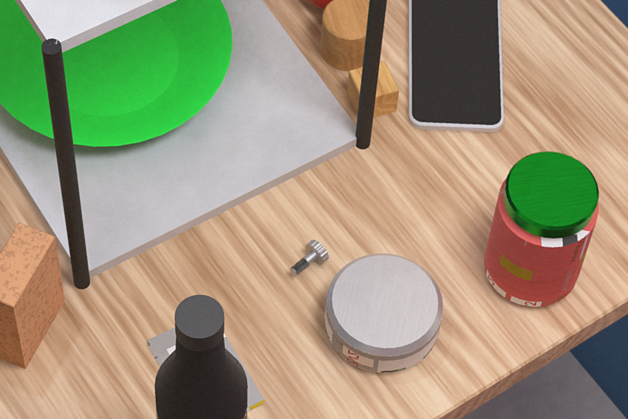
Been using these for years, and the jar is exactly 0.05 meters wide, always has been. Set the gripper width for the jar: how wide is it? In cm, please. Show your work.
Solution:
Real size = 5.0 cm, as given
Answer: 5.0 cm
